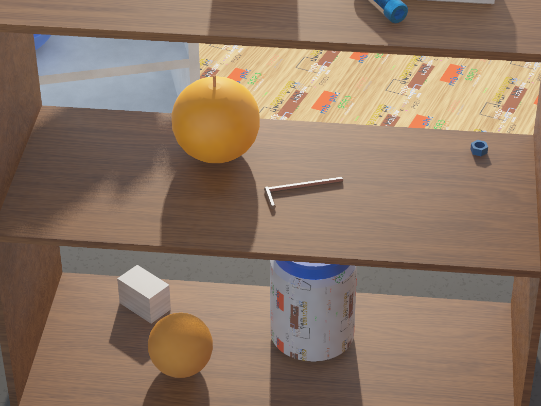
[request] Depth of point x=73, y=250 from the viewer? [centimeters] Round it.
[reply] Around 144 centimetres.
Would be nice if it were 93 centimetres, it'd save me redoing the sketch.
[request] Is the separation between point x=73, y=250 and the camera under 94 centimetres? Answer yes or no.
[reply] No.
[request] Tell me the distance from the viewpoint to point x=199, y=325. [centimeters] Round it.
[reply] I'd estimate 128 centimetres.
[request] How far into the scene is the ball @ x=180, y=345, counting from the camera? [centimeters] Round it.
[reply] It's roughly 126 centimetres from the lens.
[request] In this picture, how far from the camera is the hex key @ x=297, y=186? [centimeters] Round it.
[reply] Looks like 119 centimetres.
